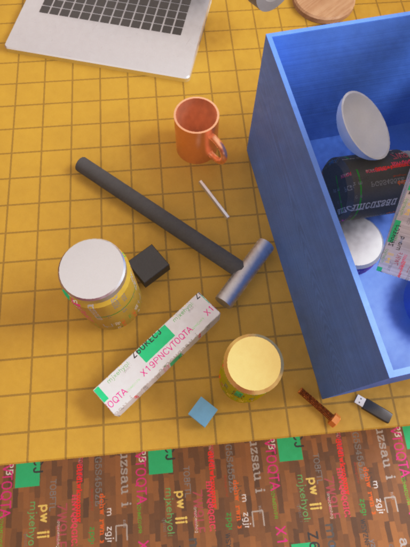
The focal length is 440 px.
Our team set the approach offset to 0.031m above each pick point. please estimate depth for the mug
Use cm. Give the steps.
Real size ≈ 6.5 cm
Edge pixels: (175, 133), (218, 129)
Apparent size = √((218 - 175)² + (133 - 129)²) = 43 px
Depth = focal length · real size / apparent size = 440 · 6.5 / 43 = 66.5 cm
